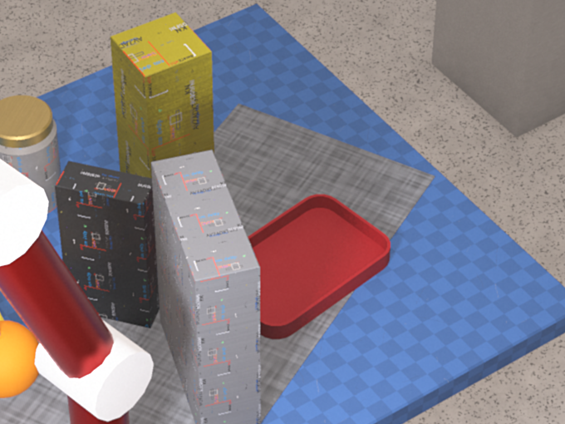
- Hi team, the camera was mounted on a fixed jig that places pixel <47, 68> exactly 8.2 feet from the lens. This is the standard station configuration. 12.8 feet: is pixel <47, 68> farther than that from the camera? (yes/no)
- No.
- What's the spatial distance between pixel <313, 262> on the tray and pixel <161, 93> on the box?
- About 0.6 feet.
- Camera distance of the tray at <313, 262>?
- About 4.8 feet.
